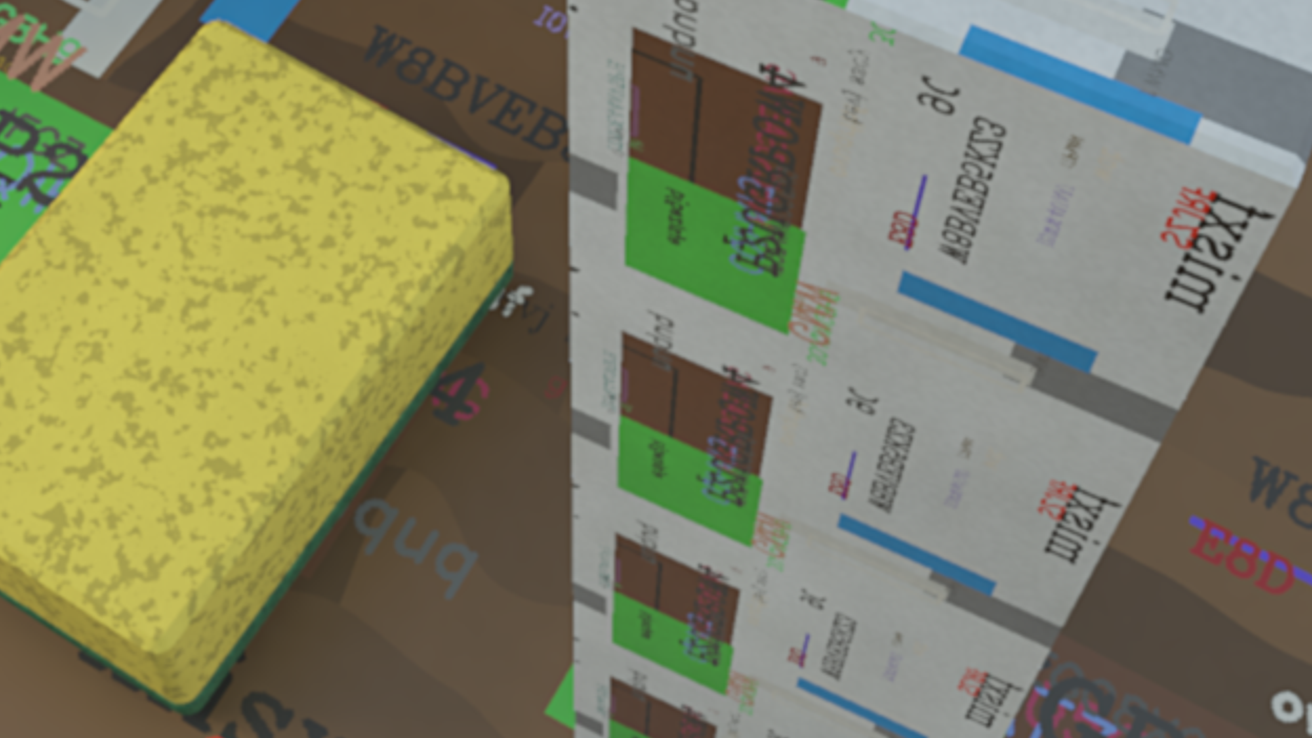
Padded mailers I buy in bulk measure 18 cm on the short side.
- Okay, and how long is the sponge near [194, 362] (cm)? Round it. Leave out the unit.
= 11
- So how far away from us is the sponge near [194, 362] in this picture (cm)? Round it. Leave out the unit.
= 42
